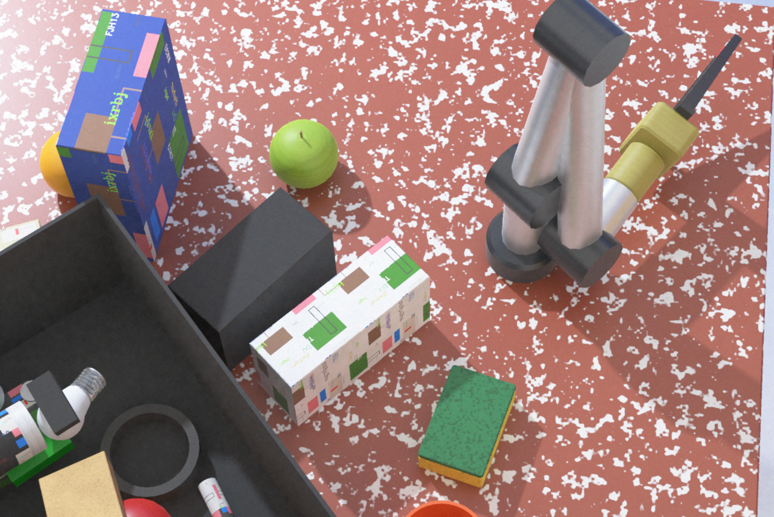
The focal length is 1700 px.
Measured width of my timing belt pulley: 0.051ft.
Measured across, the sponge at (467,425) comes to 0.2ft.
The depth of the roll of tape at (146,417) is 5.4ft.
